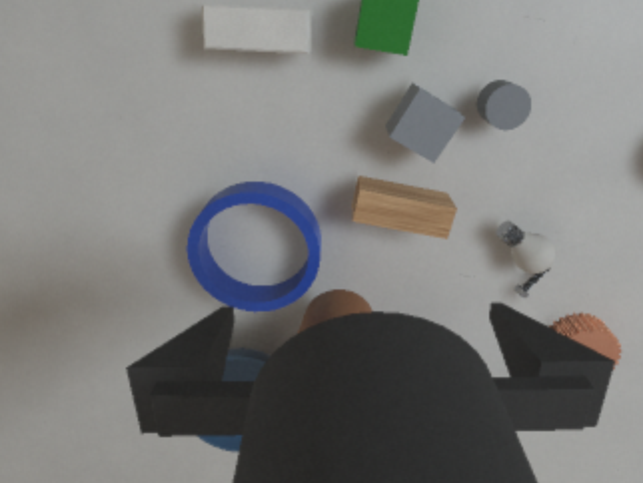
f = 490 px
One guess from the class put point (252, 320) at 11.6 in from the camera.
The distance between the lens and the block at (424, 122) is 11.5 in.
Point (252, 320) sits 15.6 in from the camera.
